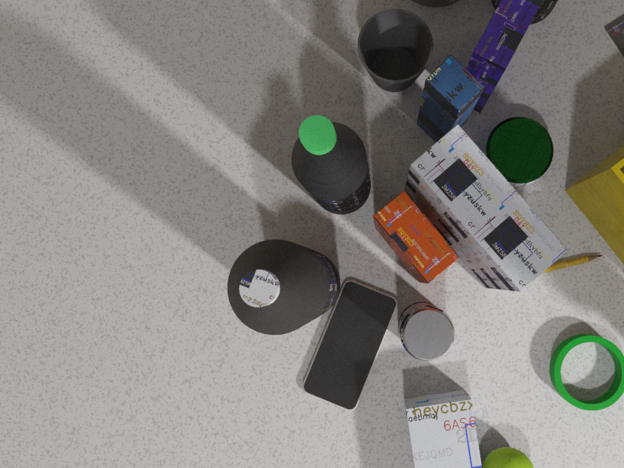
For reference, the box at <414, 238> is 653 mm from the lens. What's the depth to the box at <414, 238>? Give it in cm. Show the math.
Depth = 65.3 cm (as stated)
Answer: 65.3 cm
